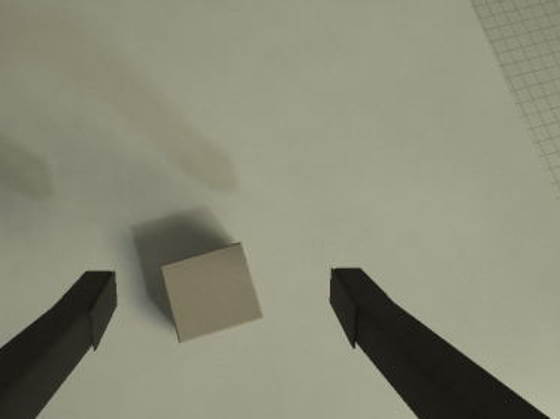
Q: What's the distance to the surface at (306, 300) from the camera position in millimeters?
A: 195 millimetres.
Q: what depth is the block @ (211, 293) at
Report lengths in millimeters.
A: 169 millimetres.
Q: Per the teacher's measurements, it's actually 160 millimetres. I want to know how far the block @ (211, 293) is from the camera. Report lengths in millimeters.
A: 160 millimetres.
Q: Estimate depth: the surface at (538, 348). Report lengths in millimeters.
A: 198 millimetres.
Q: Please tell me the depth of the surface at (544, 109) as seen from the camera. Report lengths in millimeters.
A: 962 millimetres.
